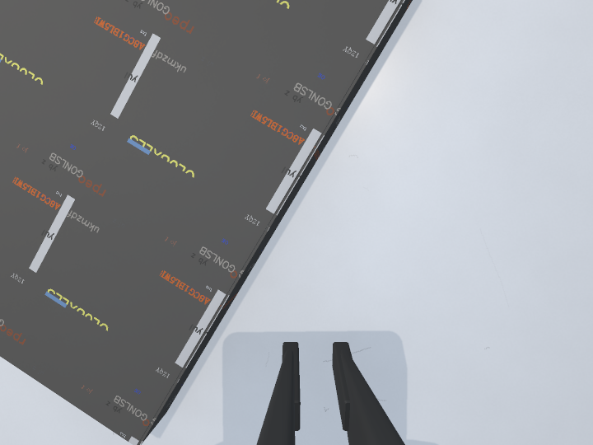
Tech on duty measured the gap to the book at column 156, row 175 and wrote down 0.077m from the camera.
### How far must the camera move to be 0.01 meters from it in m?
0.067 meters.

